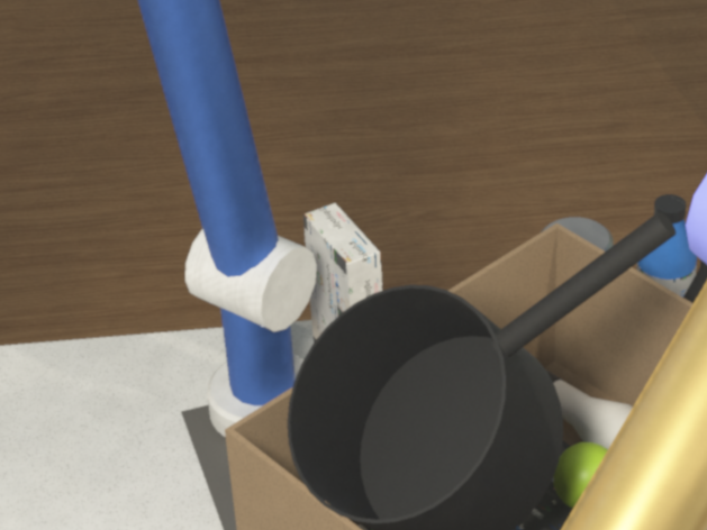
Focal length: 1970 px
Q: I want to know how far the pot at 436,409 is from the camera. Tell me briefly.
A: Close to 1.69 metres.
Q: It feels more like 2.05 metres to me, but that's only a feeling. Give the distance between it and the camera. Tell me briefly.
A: I'd say 1.69 metres.
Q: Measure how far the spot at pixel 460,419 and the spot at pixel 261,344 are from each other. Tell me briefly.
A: Estimated: 0.24 metres.
